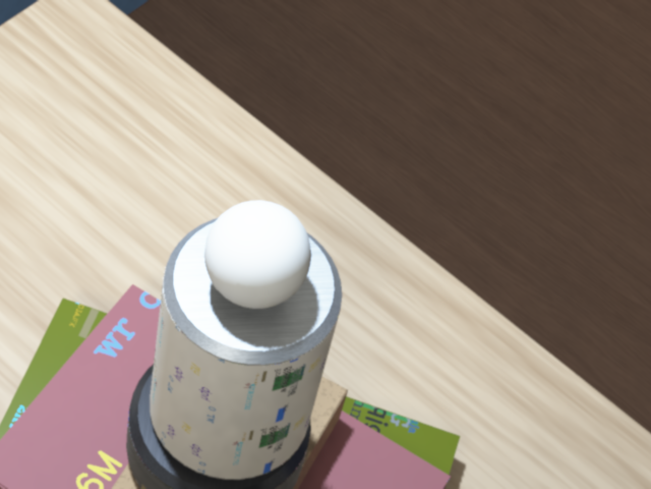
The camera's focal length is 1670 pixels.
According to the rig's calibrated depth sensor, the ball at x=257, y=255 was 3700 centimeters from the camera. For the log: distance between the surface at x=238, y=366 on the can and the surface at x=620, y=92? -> approx 174 centimeters
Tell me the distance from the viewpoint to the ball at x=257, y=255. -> I think there's been a mix-up: it looks like 64.3 centimeters, not 3700 centimeters.
